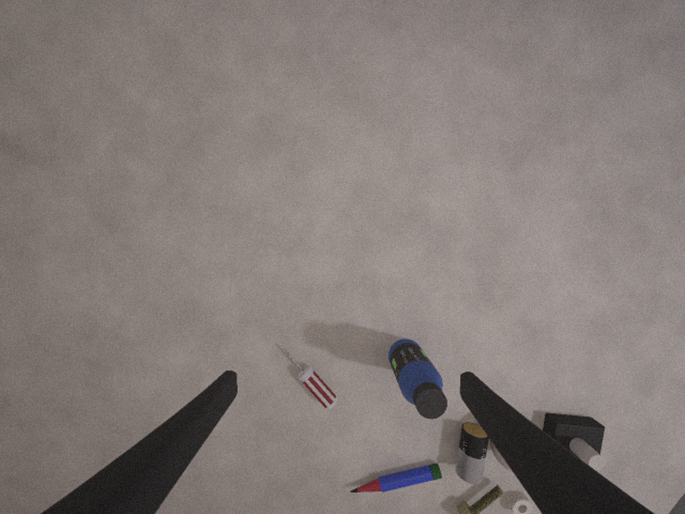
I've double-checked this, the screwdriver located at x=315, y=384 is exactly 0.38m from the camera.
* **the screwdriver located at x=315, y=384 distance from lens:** 0.38m
